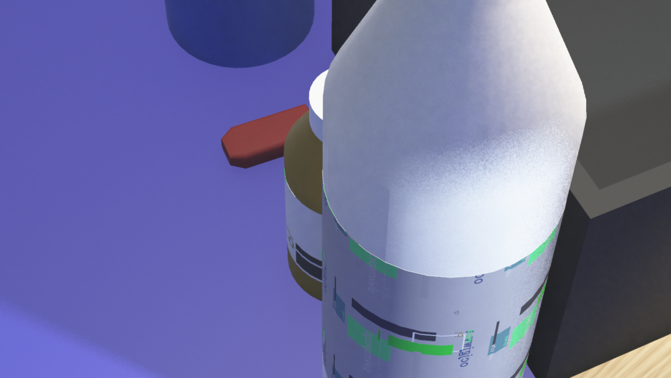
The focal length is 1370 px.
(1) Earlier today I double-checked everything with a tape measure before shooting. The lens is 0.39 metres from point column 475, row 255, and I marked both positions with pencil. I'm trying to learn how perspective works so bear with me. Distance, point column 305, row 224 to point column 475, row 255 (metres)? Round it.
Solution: 0.15 metres
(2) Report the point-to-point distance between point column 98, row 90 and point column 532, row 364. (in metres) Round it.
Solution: 0.24 metres
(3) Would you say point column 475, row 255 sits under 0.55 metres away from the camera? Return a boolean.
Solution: true
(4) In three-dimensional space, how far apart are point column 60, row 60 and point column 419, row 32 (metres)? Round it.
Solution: 0.33 metres
